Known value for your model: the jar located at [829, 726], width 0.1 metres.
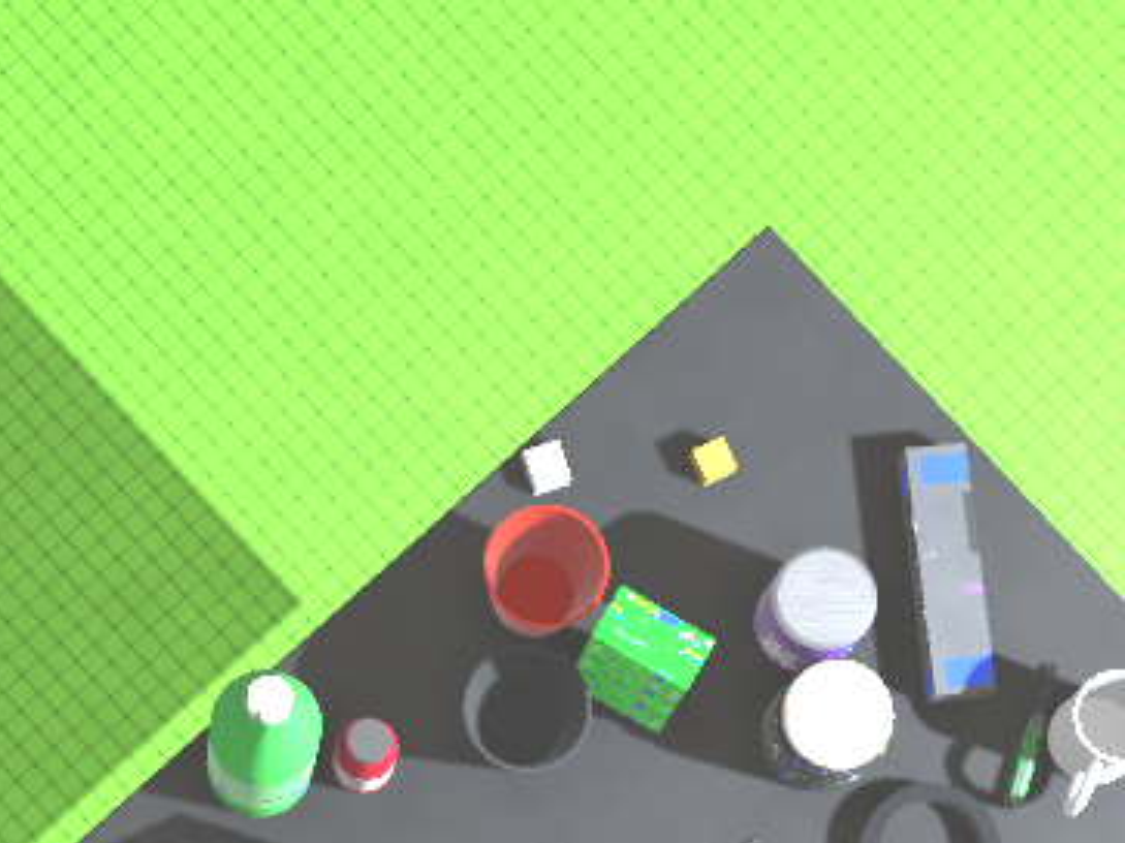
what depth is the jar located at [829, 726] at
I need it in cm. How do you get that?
True size = 10.0 cm (given)
Edge pixels: (779, 773), (875, 676)
Size in the image = sqrt((875 - 779)^2 + (773 - 676)^2) = 136 px
Focal length: about 5070 px
Depth = focal length * true size / size in the image = 5070 * 10.0 / 136 = 372.8 cm
